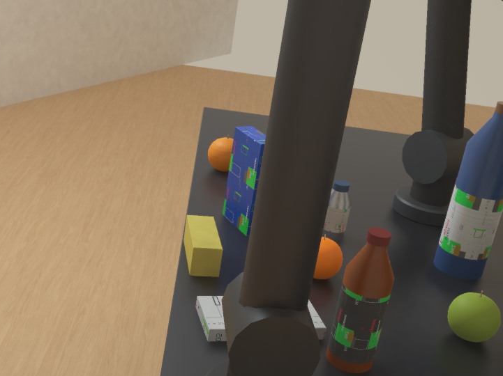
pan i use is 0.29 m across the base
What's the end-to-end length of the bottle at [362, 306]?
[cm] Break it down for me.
Distance ~ 94.8 cm
Opposite edges: (345, 371), (381, 228)
Apparent size = sqrt((381 - 345)**2 + (371 - 228)**2) = 147 px
Focal length ~ 720 px
Physical size = distance * apparent size / focal length = 94.8 * 147 / 720 = 19.4 cm
